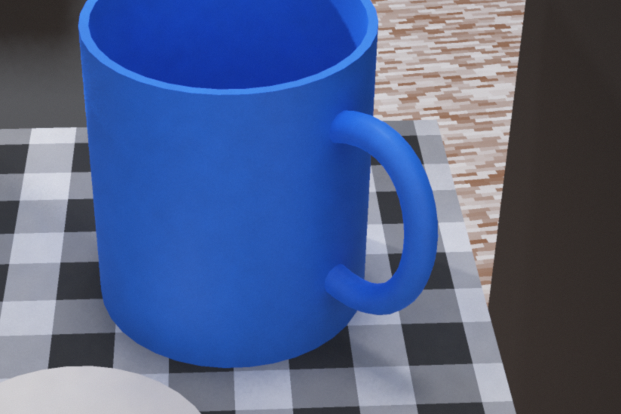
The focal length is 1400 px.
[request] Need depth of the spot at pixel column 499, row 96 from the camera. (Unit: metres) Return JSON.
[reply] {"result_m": 2.117}
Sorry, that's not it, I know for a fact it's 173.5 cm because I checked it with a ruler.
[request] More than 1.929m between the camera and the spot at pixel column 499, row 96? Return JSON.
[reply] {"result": false}
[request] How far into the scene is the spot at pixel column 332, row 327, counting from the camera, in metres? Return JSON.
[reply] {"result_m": 0.377}
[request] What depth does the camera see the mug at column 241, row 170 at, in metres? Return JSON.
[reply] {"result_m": 0.333}
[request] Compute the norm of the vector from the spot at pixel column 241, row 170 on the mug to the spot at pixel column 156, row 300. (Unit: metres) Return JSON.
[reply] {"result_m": 0.05}
